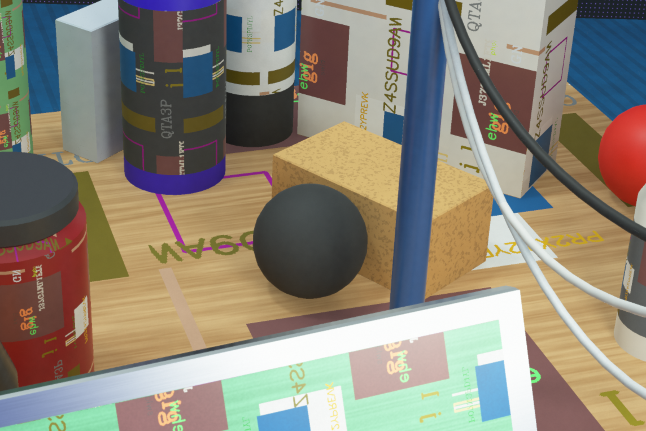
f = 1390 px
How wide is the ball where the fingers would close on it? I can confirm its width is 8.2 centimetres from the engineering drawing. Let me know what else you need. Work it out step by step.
True size ≈ 8.2 cm (your figure)
So the width is 8.2 cm.
